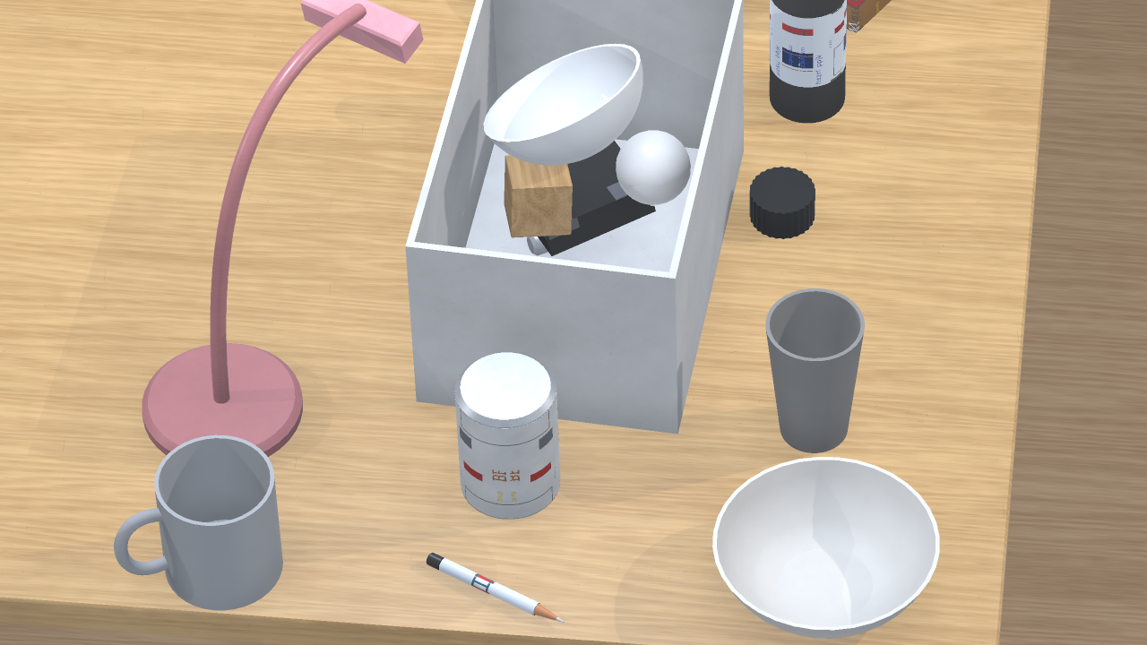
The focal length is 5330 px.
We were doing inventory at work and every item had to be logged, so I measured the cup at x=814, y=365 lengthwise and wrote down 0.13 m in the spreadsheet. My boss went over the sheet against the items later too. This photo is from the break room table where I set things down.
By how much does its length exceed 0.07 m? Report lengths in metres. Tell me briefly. That would be 0.06 m.
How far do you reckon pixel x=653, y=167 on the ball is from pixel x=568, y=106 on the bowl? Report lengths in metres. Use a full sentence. Taking depth into account, pixel x=653, y=167 on the ball and pixel x=568, y=106 on the bowl are 0.1 m apart.
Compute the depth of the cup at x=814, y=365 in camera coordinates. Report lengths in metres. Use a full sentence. In camera coordinates, the cup at x=814, y=365 has a depth of 4.02 m.
